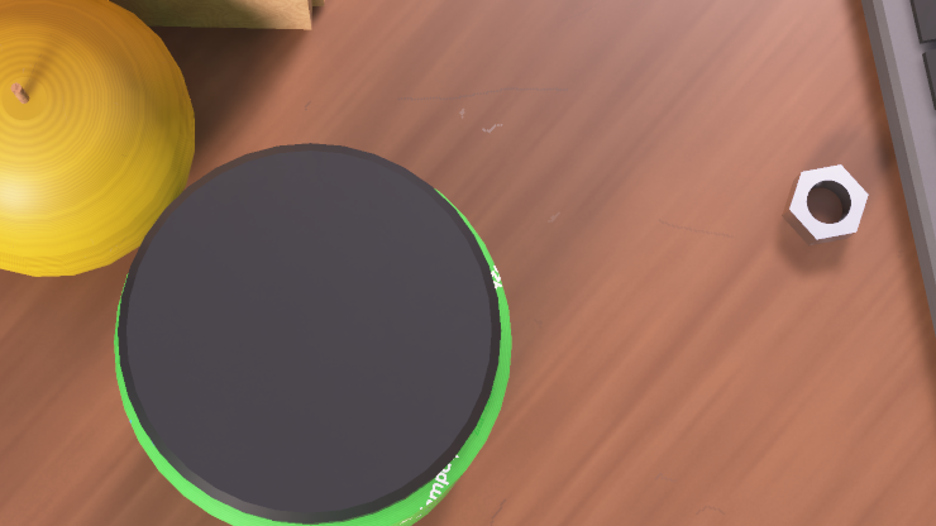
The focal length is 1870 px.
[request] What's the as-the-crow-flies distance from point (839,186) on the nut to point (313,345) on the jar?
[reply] 8.2 in
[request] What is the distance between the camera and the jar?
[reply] 14.4 in
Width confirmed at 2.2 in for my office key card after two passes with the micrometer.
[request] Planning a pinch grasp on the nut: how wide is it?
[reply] 0.8 in
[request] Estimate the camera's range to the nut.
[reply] 20.3 in
